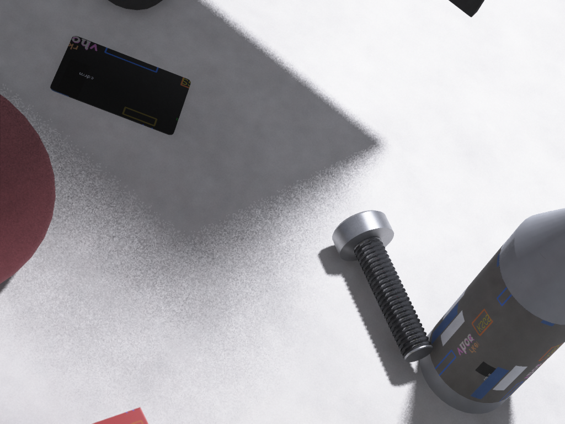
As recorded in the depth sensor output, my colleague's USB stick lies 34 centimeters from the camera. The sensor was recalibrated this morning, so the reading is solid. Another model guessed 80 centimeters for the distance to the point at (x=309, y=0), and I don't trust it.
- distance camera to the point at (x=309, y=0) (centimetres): 95
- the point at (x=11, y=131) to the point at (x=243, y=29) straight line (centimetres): 22
